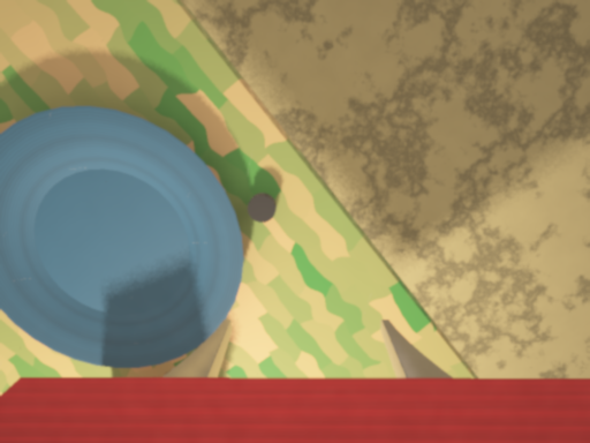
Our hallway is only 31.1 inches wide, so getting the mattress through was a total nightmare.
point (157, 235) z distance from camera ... 14.3 inches.
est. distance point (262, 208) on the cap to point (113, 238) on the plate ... 6 inches.
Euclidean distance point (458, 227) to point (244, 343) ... 33.5 inches.
